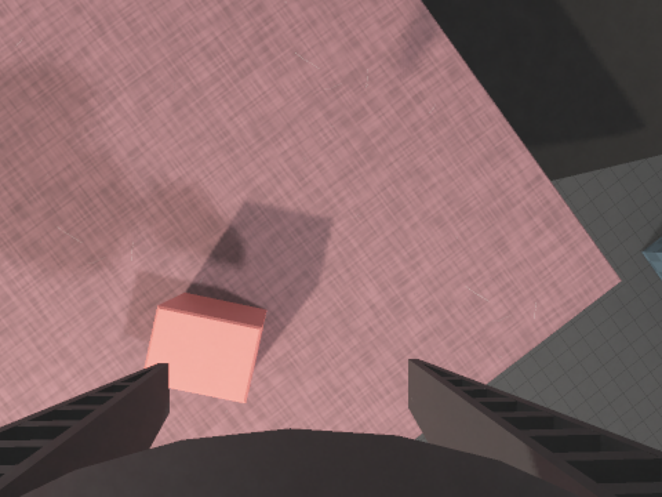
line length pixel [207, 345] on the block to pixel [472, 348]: 0.2 meters
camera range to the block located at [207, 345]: 0.24 meters
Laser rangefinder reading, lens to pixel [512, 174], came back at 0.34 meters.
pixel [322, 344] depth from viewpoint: 0.33 meters
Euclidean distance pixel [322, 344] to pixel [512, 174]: 0.19 meters
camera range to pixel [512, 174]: 0.34 meters
